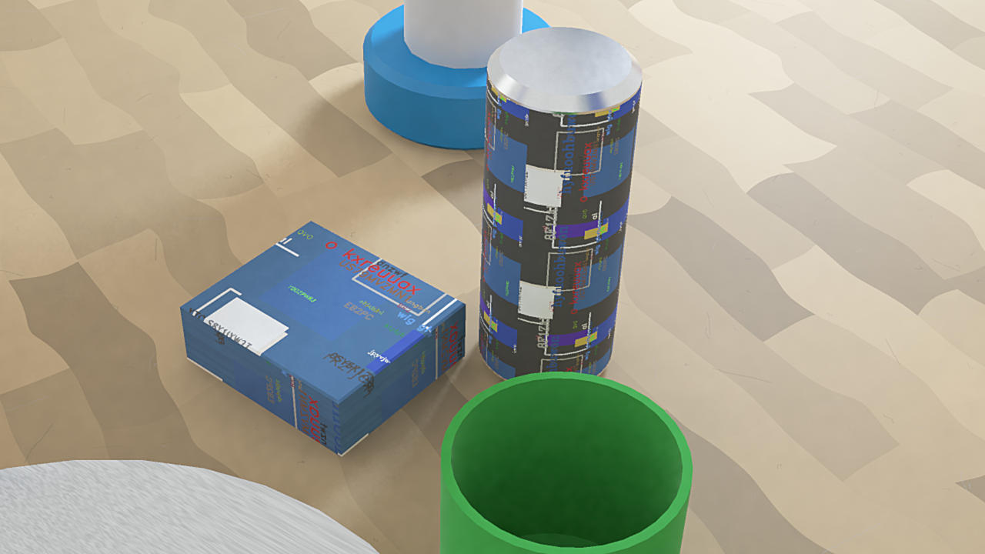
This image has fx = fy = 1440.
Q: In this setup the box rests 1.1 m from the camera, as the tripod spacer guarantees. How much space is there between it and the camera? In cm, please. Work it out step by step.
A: Depth ≈ 110.0 cm (from the question)
Answer: 110.0 cm
